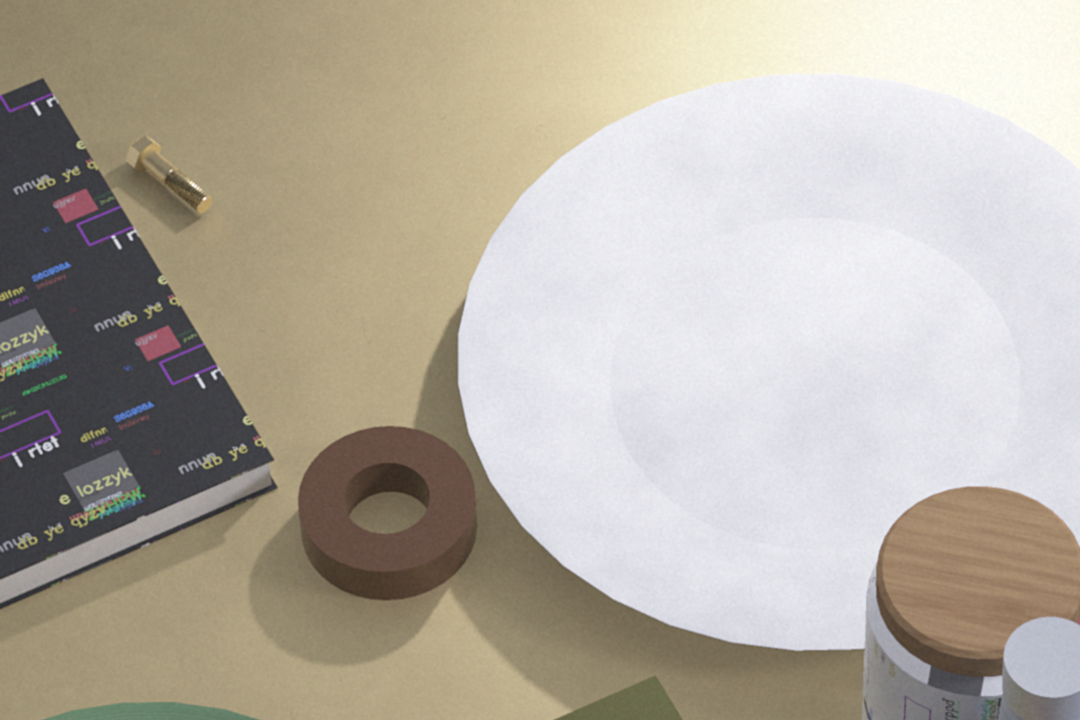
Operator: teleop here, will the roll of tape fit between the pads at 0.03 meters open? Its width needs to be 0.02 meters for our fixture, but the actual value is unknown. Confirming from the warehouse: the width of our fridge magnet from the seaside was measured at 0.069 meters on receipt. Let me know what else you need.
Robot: No.
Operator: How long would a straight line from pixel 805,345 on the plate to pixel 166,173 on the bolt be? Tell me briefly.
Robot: About 0.26 meters.
